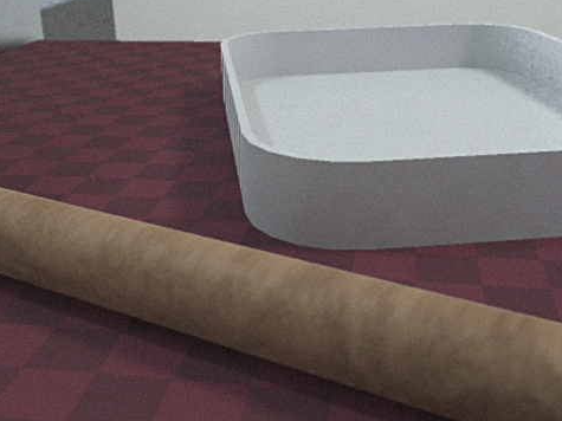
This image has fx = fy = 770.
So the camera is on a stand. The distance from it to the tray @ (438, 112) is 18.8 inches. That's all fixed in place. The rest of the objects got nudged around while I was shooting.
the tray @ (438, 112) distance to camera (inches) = 18.8
